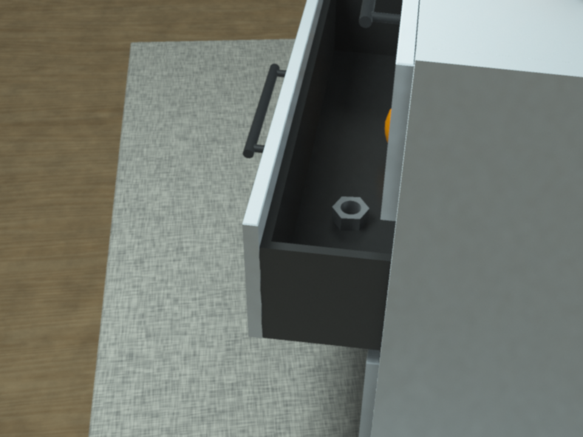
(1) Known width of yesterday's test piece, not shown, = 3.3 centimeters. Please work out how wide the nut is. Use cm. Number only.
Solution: 3.5
